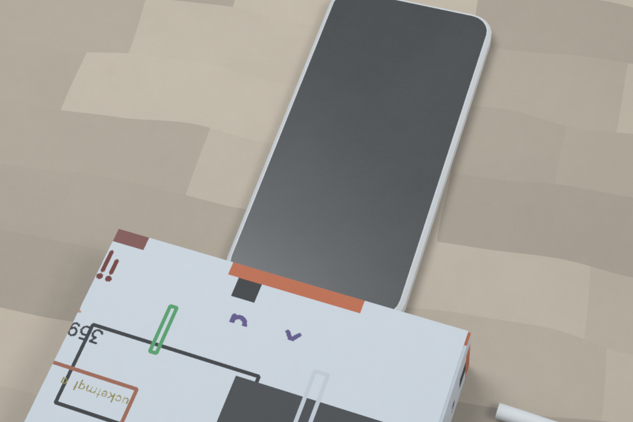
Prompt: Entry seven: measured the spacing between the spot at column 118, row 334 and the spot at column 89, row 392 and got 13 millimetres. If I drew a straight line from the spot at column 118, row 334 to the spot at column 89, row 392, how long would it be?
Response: 13 millimetres

